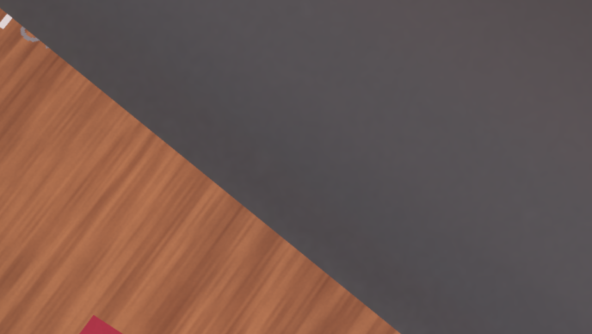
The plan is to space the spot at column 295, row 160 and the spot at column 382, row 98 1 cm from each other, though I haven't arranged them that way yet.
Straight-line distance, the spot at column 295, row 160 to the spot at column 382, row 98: 1.3 cm.
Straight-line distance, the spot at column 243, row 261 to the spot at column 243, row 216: 1.4 cm.
